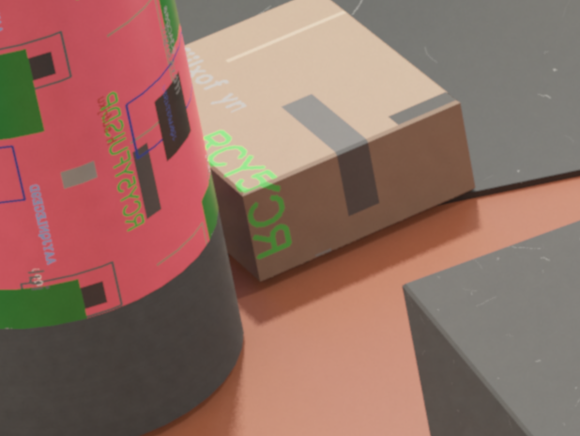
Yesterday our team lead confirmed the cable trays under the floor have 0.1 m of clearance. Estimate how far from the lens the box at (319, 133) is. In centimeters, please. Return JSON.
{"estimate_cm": 142}
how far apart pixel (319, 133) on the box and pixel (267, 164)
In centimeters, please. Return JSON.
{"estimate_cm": 2}
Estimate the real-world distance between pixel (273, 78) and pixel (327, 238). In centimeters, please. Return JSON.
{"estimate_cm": 6}
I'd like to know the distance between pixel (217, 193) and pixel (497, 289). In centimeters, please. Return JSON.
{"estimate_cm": 18}
